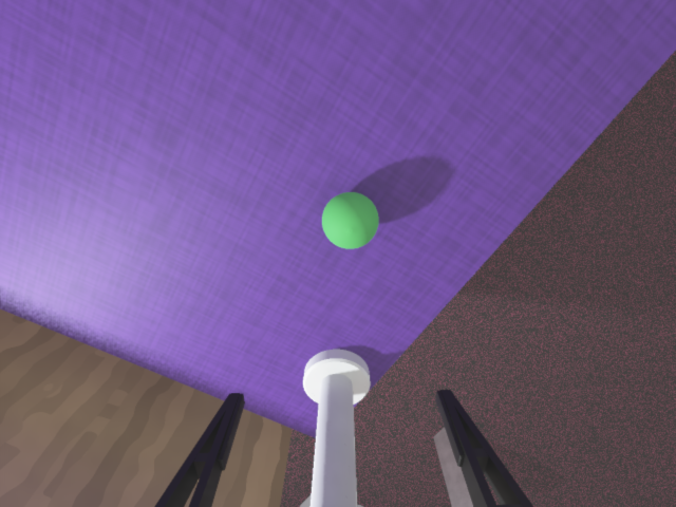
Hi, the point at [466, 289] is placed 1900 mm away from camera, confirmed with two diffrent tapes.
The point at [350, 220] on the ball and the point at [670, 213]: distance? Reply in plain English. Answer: Straight-line distance, the point at [350, 220] on the ball to the point at [670, 213]: 2130 mm.
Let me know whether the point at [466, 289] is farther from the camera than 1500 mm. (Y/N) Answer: Y
